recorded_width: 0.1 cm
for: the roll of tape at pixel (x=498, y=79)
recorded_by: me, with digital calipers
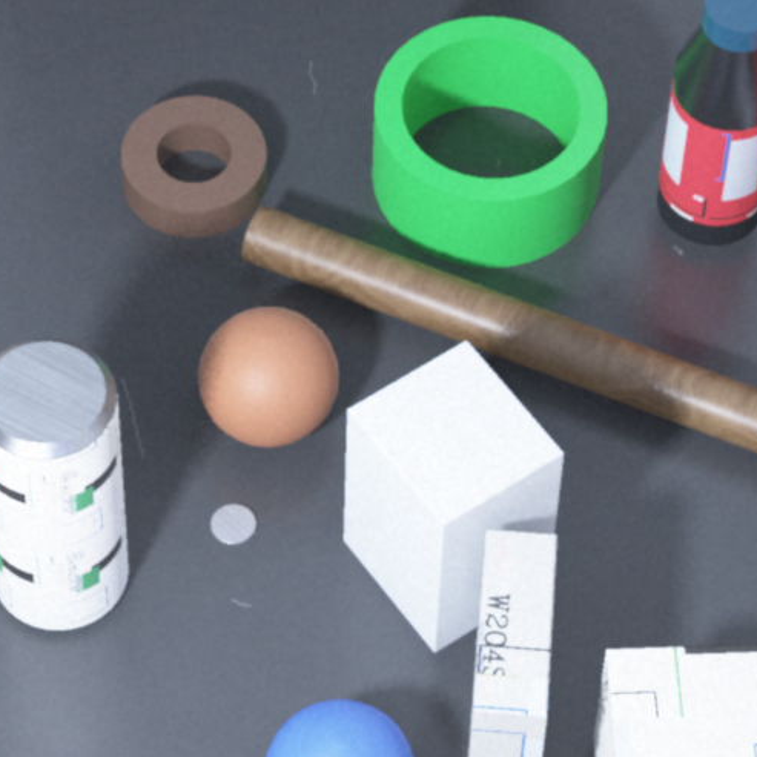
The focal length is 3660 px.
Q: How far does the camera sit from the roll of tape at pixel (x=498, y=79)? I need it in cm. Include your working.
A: 0.1 cm can't be right, so I'll go by the picture.
Actual size ~ 9.7 cm
Endpoints: (373, 142), (604, 142)
Apparent size = 604 - 373 = 231 px
Distance = focal length * actual size / apparent size = 3660 * 9.7 / 231 = 153.7 cm
